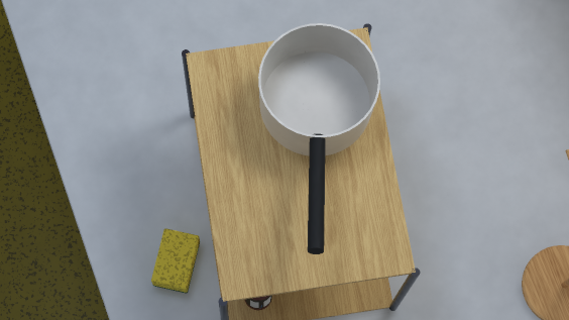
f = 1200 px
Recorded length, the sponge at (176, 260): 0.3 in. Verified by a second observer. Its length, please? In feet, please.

Roughly 0.3 ft. The 0.3 in figure must have the wrong number or unit.

